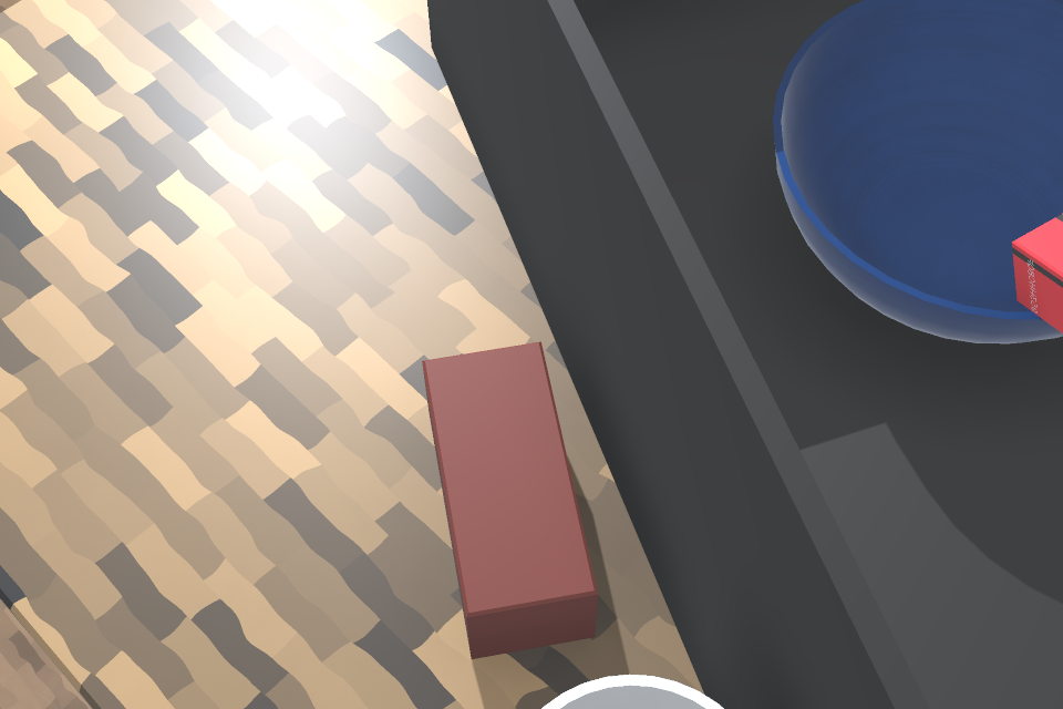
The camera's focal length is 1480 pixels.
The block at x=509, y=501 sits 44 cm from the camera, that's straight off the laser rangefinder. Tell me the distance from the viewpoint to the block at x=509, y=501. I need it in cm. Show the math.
Depth ≈ 44.0 cm (from the question)
So the depth is 44.0 cm.
